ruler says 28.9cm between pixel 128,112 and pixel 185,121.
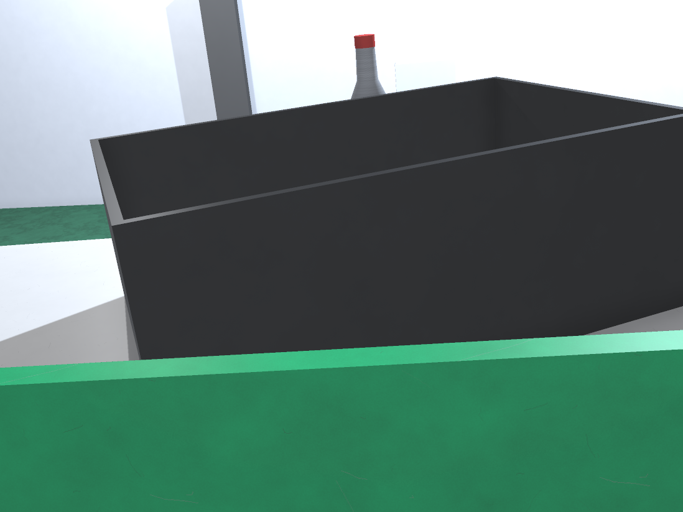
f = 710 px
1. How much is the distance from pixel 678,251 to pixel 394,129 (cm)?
about 43.1cm
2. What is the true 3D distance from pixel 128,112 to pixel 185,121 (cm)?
28.9cm
